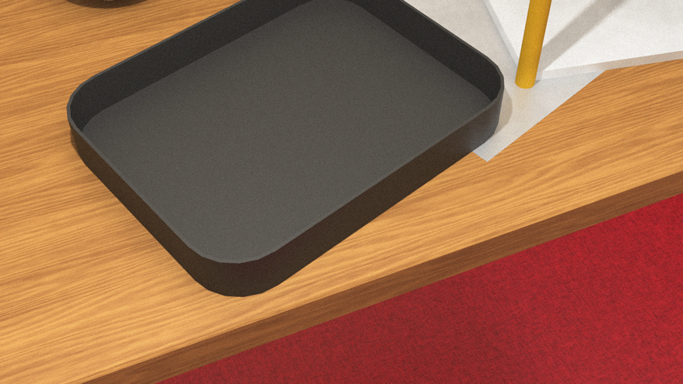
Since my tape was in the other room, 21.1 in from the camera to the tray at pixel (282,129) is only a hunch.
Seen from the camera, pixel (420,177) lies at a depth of 23 in.
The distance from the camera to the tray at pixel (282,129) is 24.5 in.
